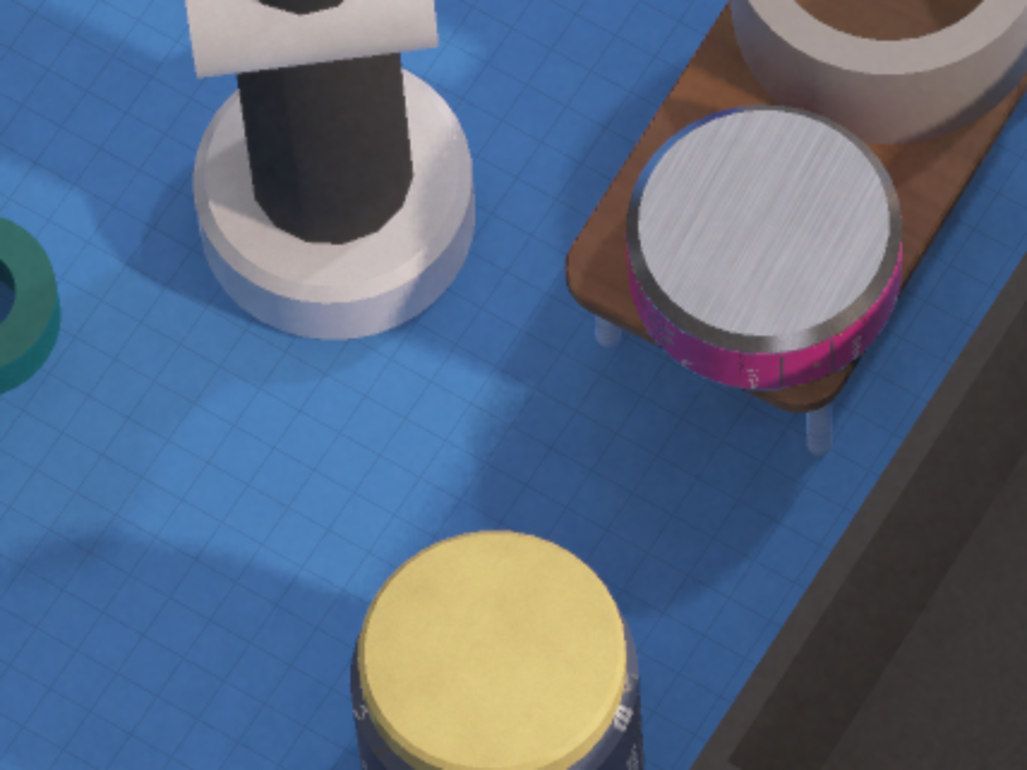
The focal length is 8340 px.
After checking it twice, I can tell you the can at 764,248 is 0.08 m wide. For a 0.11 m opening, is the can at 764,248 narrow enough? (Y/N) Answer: Y
